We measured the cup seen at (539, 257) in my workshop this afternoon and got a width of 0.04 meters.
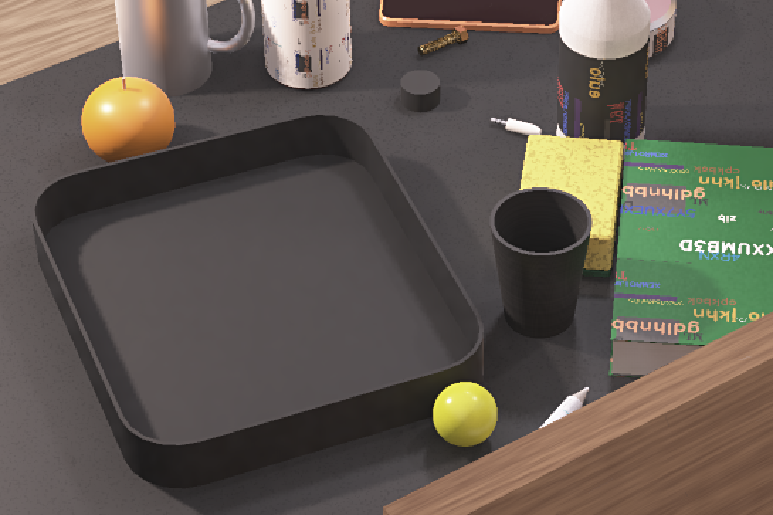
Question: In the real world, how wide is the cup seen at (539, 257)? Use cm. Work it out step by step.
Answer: Physical size = 4.0 cm, as given
So the width is 4.0 cm.
